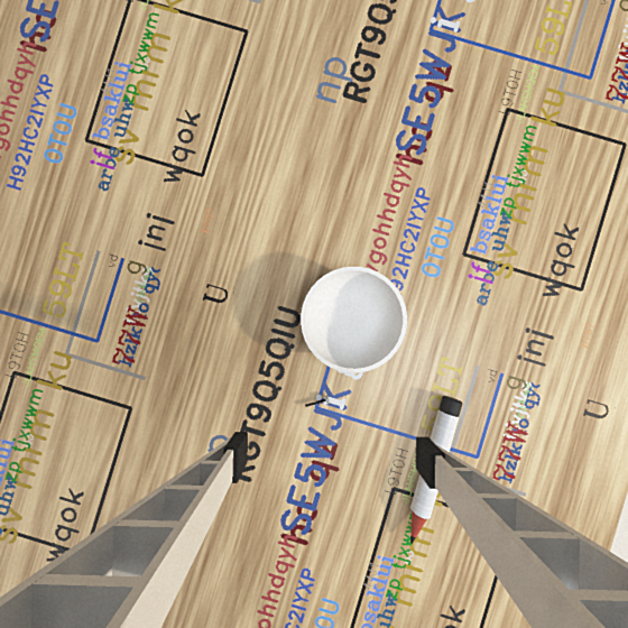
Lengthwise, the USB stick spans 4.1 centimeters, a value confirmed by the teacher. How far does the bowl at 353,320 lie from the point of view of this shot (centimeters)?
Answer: 25.4 centimeters.
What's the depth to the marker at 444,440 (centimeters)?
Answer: 24.1 centimeters.
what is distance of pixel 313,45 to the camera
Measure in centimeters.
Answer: 26 centimeters.
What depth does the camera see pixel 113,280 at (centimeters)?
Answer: 25.9 centimeters.
